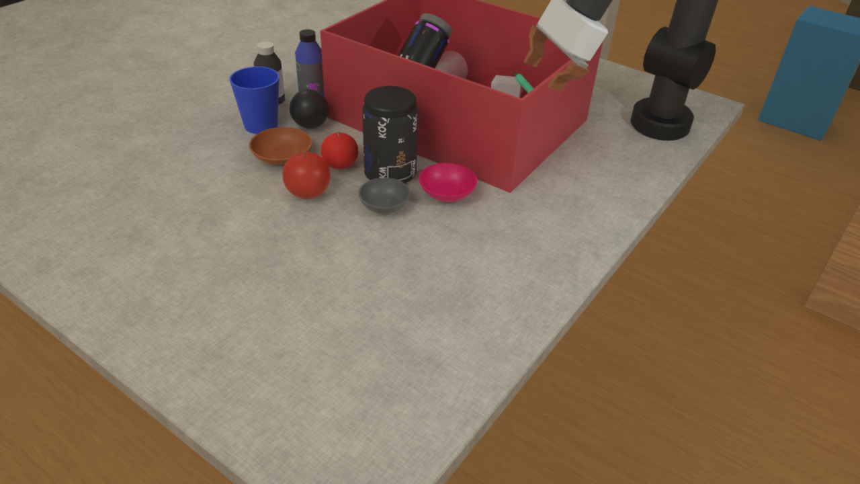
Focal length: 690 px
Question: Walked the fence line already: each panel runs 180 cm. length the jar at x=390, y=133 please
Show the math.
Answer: Distance from the camera: about 111.0 cm
Edge pixels: (390, 86), (390, 177)
Apparent span = 177 - 86 = 91 px
Actual span = distance from the camera * apparent span / focal length = 111.0 * 91 / 690 = 14.6 cm
